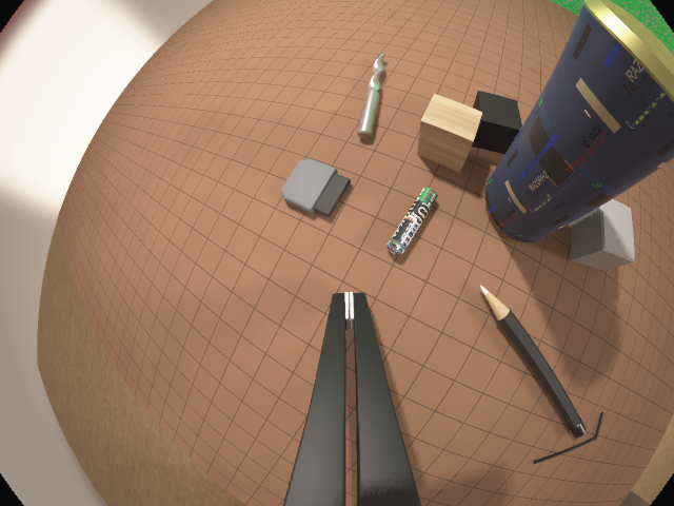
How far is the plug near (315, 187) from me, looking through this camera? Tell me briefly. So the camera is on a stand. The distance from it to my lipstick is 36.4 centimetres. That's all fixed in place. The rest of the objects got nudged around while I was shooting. Roughly 15.6 centimetres from the viewpoint.
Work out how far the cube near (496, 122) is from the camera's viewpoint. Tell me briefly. Looks like 11.7 centimetres.
